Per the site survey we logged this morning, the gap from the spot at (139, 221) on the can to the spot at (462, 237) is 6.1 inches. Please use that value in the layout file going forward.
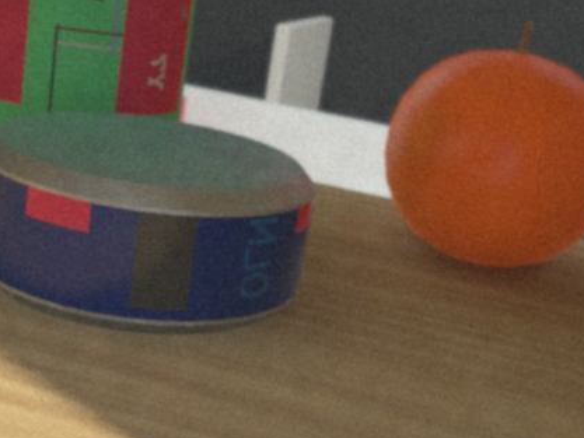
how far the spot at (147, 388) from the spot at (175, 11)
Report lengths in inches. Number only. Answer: 7.1
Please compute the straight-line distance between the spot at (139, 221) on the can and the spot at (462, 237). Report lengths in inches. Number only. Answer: 6.1
